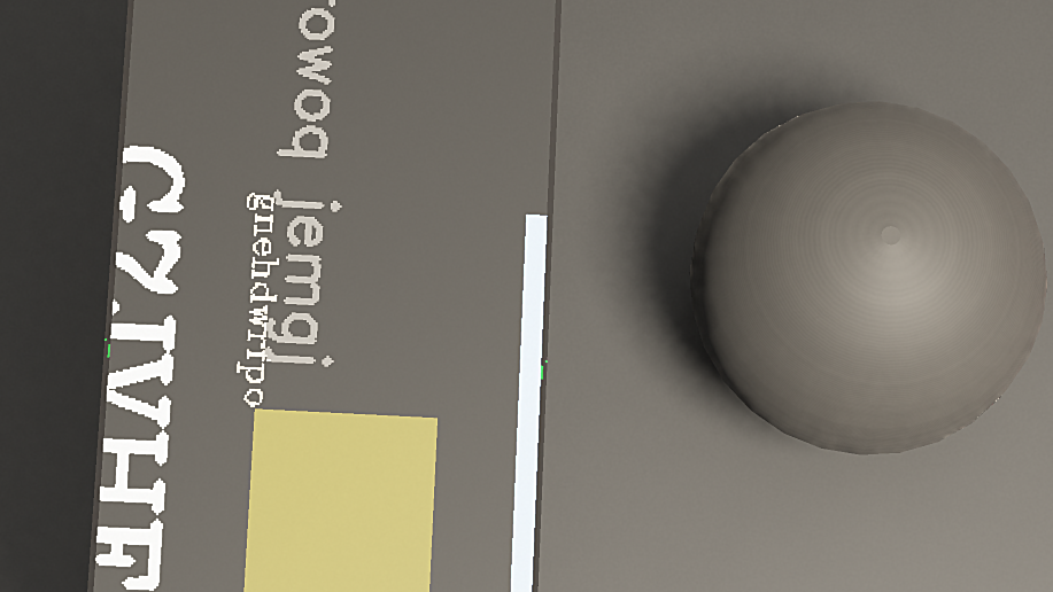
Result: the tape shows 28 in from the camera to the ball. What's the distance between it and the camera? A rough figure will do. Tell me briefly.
The ball sits 28 in from the camera.
